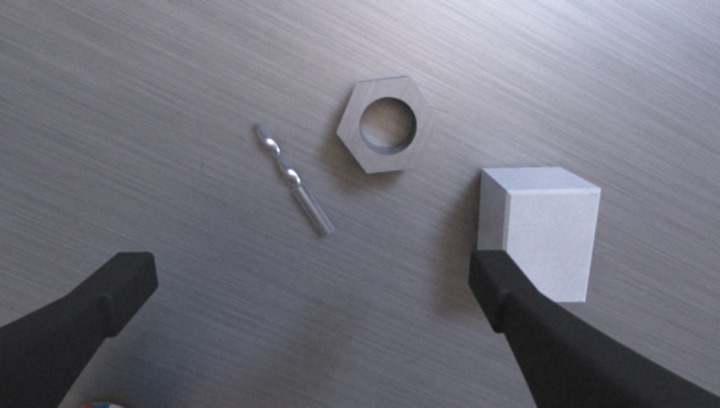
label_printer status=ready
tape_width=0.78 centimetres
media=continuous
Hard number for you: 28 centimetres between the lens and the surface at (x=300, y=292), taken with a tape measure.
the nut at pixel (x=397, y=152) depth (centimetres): 23
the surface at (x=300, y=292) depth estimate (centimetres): 28
